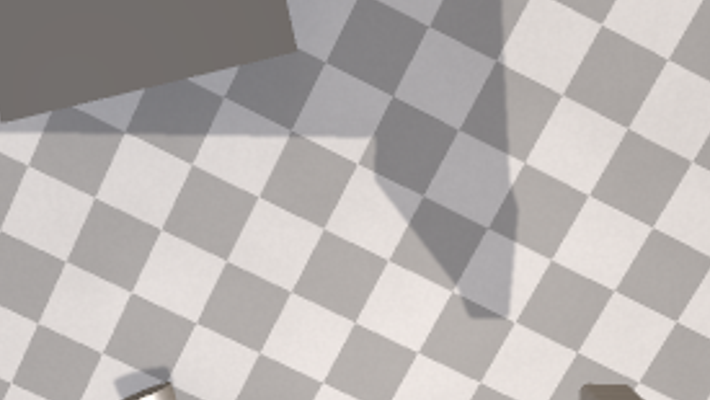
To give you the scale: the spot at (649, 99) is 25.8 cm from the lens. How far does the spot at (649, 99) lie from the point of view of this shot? 25.8 cm, going by the figure you gave.
